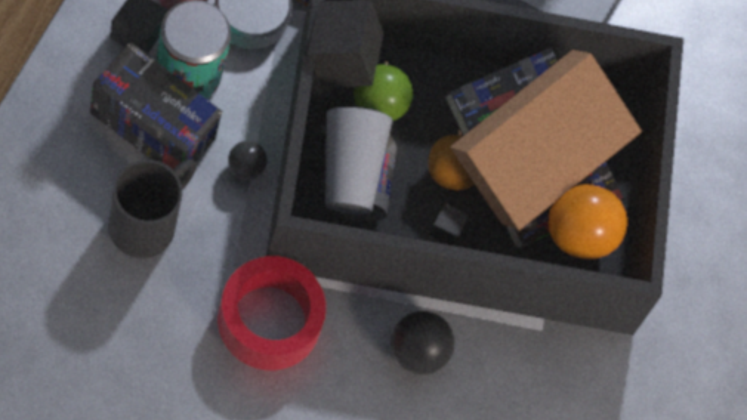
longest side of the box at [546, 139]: 17 cm
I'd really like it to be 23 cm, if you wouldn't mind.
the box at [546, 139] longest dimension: 17 cm
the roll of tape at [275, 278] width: 11 cm
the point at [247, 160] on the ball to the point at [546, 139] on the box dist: 32 cm
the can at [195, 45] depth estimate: 262 cm
